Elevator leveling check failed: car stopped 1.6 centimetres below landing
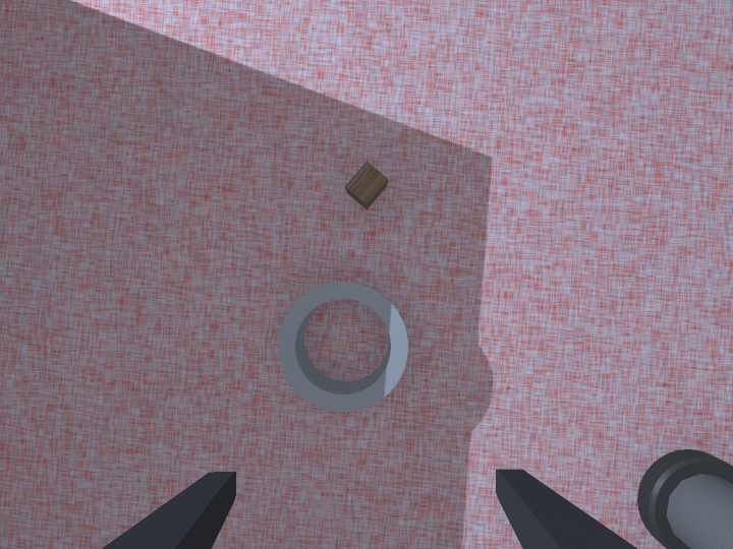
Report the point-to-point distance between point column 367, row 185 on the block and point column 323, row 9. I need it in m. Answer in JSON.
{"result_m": 0.174}
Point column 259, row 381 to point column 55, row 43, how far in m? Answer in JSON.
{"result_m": 0.361}
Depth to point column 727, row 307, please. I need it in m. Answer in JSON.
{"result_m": 0.404}
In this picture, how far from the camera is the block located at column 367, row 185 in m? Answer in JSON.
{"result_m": 0.381}
